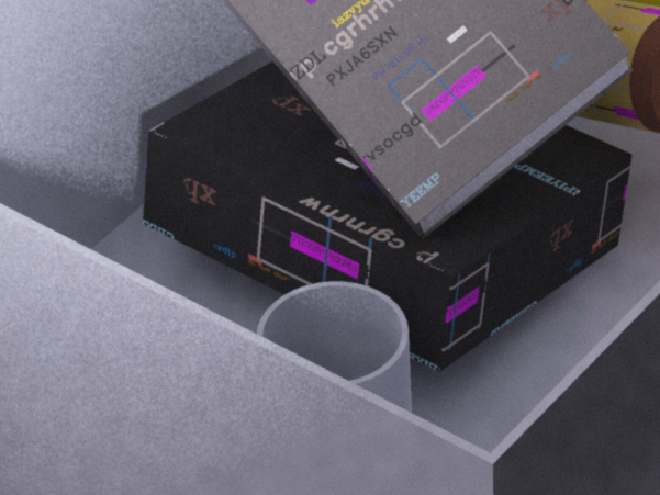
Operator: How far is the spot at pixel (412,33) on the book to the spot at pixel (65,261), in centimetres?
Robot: ~26 centimeters
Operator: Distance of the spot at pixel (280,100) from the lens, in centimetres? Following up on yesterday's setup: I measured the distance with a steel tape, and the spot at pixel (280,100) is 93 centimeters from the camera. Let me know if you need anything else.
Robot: 93 centimeters
